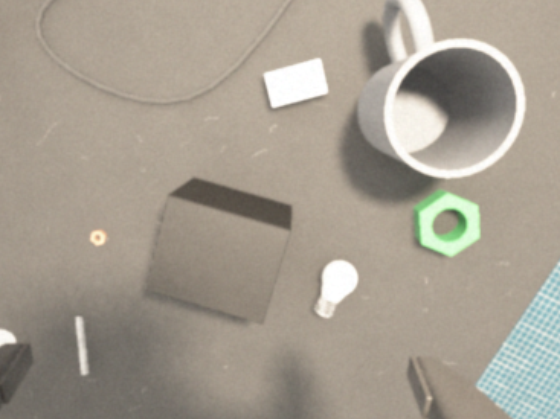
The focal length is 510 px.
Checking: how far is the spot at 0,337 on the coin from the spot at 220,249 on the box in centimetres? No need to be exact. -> 24
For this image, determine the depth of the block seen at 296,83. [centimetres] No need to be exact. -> 35
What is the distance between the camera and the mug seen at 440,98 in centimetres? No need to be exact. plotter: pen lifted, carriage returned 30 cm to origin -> 36
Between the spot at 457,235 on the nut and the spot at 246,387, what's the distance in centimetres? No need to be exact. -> 20
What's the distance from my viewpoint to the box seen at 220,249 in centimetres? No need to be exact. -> 30
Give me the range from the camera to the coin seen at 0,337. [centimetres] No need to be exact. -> 41
